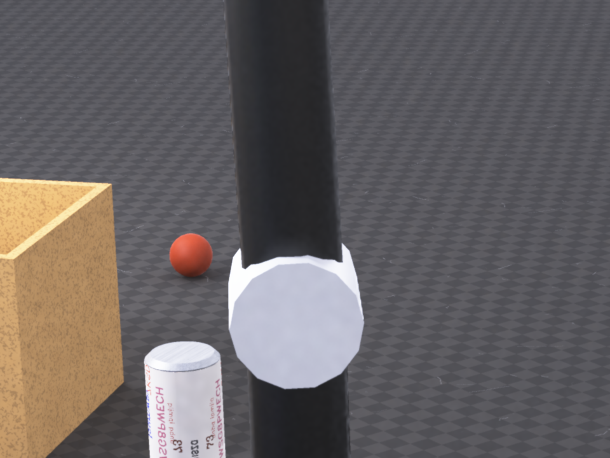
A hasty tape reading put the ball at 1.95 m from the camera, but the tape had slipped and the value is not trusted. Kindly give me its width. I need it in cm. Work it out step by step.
Depth ≈ 242.4 cm
Endpoints: (169, 255), (212, 255)
Size in the image = 212 - 169 = 43 px
Focal length ≈ 2650 px
Actual size = depth · size in the image / focal length = 242.4 · 43 / 2650 = 3.9 cm
